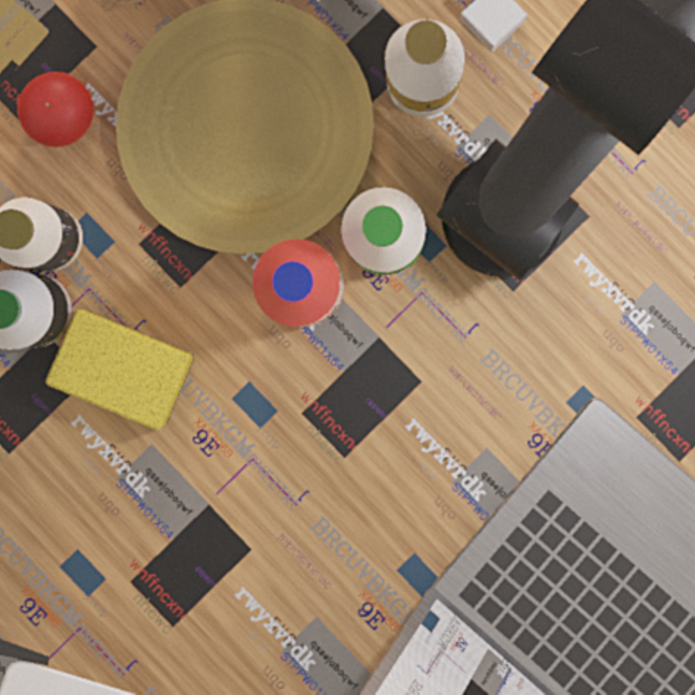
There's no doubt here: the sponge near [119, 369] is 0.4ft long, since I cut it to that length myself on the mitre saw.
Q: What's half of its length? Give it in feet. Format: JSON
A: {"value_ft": 0.2}
